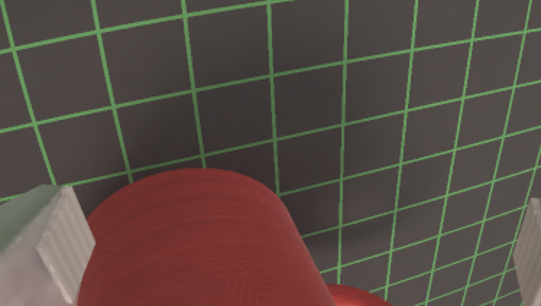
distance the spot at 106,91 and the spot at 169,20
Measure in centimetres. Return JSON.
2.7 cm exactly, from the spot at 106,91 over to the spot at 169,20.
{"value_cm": 2.7}

